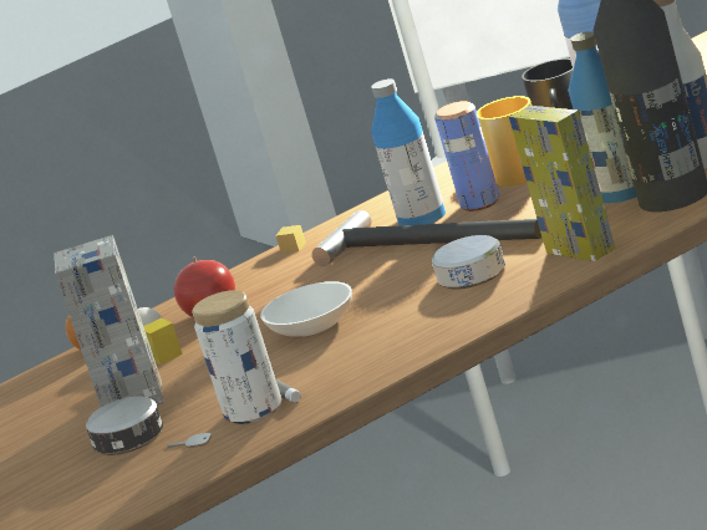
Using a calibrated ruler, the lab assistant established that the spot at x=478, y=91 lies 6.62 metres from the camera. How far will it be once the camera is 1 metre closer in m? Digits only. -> 5.62
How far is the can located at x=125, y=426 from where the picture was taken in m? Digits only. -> 3.12
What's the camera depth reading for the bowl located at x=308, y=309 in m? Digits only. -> 3.35
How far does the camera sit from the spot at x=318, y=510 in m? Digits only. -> 4.82
